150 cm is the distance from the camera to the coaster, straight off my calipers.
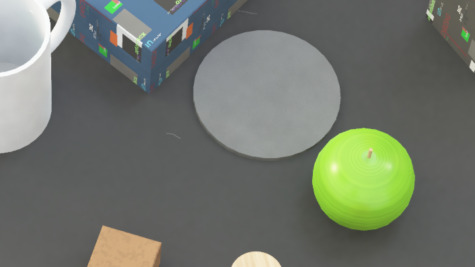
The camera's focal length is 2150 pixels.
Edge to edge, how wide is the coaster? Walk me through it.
Distance from the camera = 150.0 cm (given)
Endpoints: (193, 95), (340, 95)
Size in pixels = 340 - 193 = 147 px
Real size = distance from the camera × size in pixels / focal length = 150.0 × 147 / 2150 = 10.3 cm
